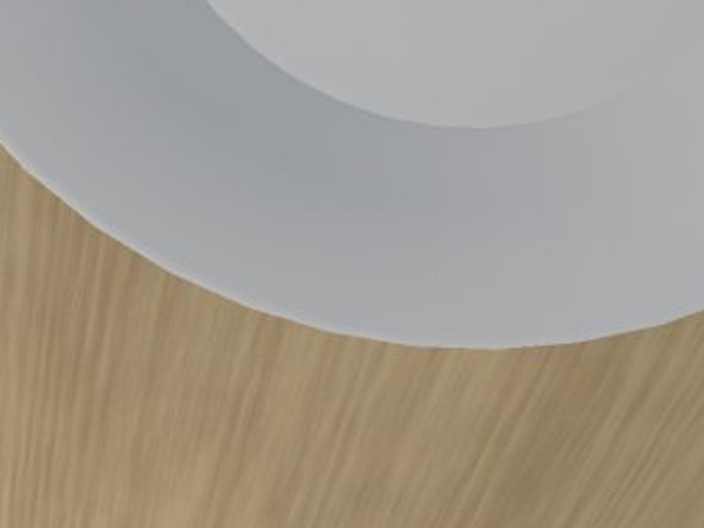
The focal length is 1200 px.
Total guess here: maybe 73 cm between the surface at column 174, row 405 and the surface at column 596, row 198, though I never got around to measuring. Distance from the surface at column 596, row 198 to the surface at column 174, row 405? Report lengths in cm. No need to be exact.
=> 12 cm
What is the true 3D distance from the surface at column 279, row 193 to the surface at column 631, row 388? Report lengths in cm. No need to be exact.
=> 10 cm
